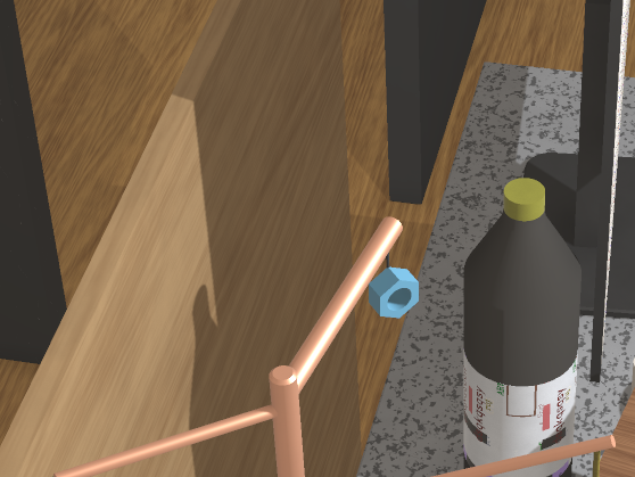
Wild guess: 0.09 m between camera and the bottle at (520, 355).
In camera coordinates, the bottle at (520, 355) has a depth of 1.55 m.
